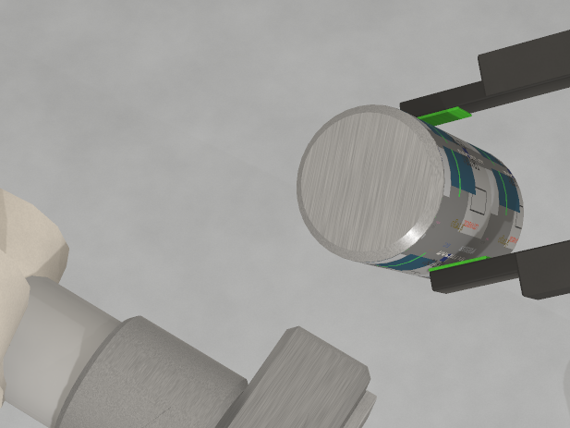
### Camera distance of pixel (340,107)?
That's 44.1 inches.

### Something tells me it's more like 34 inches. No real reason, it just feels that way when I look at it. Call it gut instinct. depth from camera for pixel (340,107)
Depth: 44.1 inches.

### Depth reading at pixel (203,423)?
26.2 inches, roughly.

